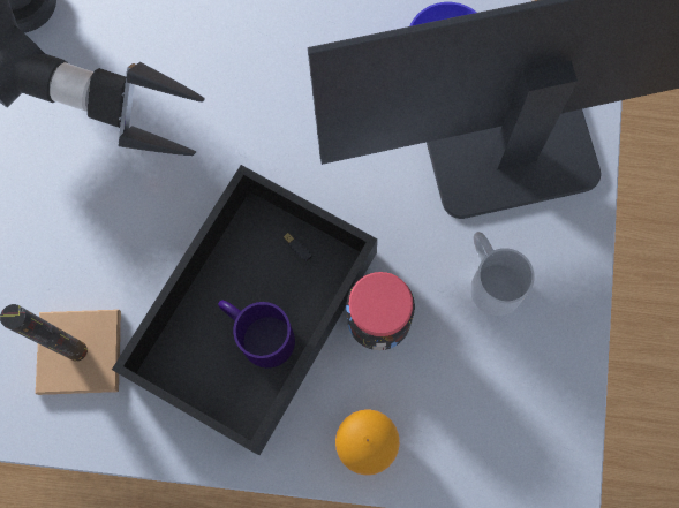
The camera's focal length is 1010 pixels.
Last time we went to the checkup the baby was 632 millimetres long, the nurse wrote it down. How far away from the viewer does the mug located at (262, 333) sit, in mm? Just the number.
1307
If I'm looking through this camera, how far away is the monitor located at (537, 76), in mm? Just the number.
1092
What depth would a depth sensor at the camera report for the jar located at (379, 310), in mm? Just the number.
1205
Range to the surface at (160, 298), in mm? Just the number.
1251
